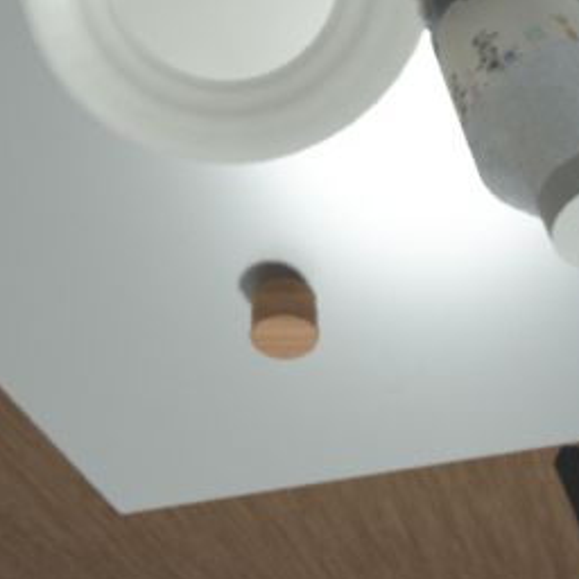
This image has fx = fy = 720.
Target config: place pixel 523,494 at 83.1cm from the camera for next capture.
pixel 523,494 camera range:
204.8cm
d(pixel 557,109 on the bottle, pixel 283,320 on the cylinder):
18.3cm
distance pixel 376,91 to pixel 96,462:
32.8cm
